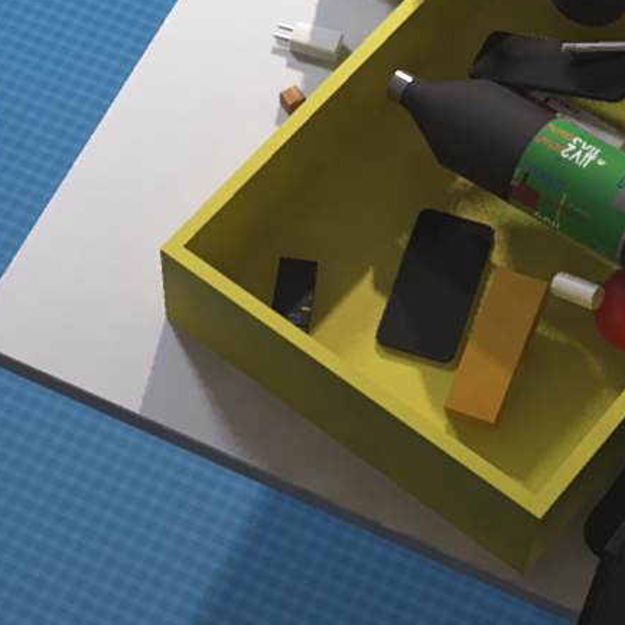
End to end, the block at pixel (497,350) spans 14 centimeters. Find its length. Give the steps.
True size ≈ 14.0 cm (your figure)
Answer: 14.0 cm
